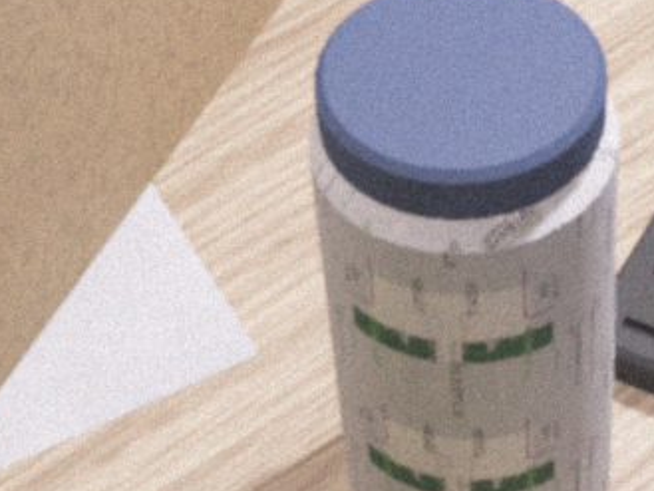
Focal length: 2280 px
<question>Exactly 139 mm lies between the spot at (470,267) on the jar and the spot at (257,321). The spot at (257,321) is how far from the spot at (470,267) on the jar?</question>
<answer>139 mm</answer>
